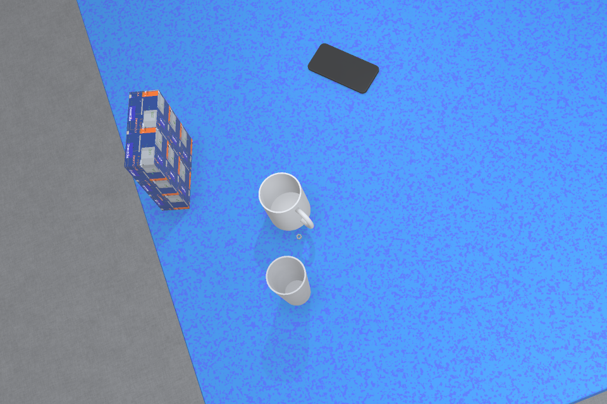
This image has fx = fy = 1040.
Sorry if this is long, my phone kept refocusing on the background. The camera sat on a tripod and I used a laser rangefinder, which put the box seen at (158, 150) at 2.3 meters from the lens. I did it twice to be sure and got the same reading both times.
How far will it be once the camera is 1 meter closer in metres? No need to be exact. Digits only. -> 1.3
